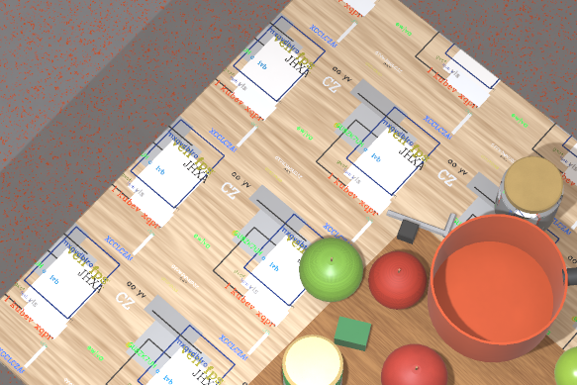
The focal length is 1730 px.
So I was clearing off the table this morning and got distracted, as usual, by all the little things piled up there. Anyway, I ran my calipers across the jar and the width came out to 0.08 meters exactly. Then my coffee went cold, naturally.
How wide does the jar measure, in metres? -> 0.08 meters, going by the figure you gave.
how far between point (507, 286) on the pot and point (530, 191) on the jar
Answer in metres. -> Straight line: 0.14 meters.
